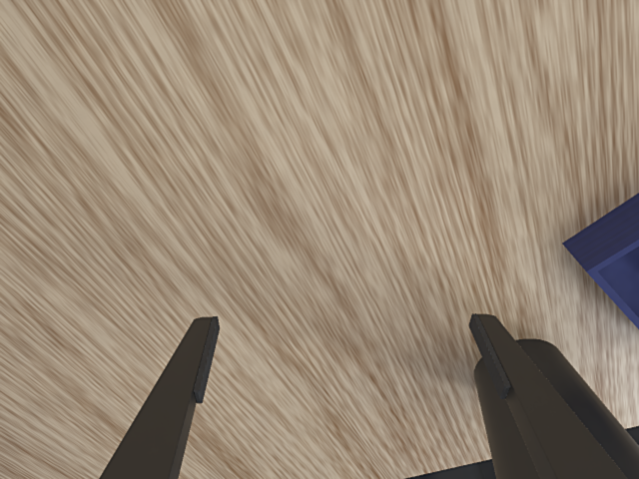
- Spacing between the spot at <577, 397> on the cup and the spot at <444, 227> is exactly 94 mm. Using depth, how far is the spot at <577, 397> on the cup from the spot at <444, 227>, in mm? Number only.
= 94
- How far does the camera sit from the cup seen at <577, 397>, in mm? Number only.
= 181
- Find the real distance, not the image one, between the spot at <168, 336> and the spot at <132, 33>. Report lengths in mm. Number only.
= 139
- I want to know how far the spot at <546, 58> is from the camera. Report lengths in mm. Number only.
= 139
